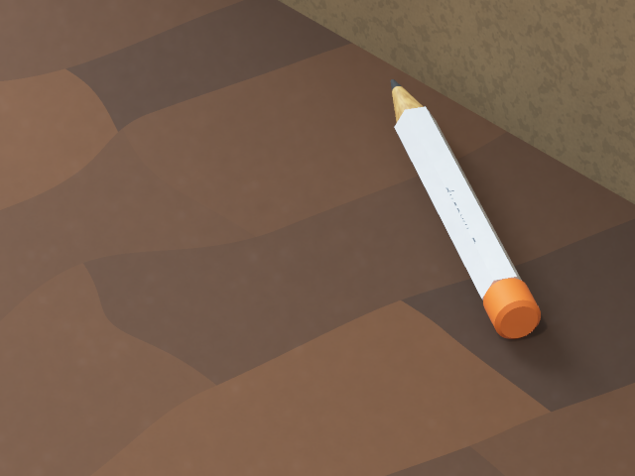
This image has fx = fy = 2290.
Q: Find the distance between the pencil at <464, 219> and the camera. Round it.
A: 0.52 meters
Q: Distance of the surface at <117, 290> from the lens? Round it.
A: 0.52 meters
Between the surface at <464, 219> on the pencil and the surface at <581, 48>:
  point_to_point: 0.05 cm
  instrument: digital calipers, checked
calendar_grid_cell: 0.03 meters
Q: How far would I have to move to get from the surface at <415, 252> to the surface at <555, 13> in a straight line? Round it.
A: 0.07 meters
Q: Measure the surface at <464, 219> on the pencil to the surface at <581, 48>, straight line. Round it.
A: I think there's been a mix-up: it looks like 0.05 meters, not 0.05 cm.
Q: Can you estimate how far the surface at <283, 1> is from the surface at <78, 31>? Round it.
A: 0.06 meters
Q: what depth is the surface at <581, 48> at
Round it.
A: 0.54 meters
